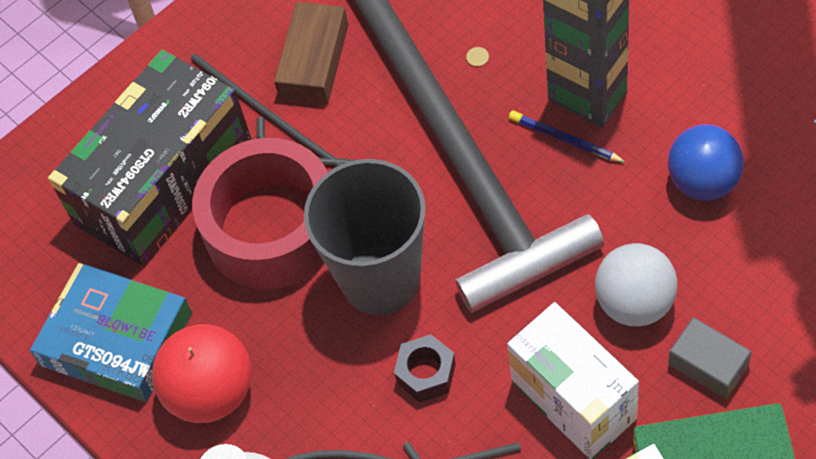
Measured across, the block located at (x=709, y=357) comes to 5 cm.
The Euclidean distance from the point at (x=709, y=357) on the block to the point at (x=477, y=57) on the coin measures 32 cm.
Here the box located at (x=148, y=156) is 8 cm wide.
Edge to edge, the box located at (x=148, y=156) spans 8 cm.
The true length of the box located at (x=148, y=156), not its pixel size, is 14 cm.
